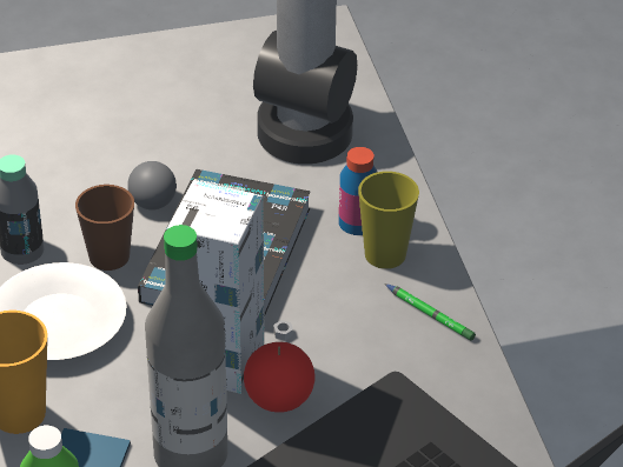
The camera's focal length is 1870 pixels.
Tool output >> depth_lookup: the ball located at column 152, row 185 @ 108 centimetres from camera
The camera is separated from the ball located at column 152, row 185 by 108 centimetres.
